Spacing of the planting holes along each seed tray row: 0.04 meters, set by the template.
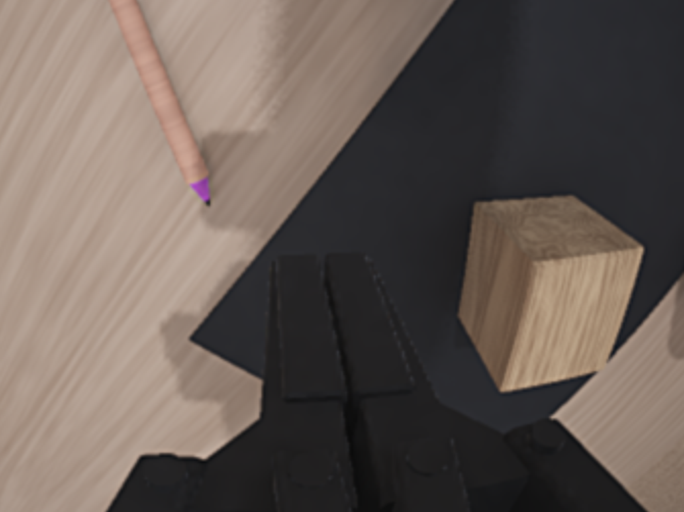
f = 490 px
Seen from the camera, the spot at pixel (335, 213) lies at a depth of 0.184 meters.
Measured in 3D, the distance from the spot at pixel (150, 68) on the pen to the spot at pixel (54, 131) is 0.049 meters.
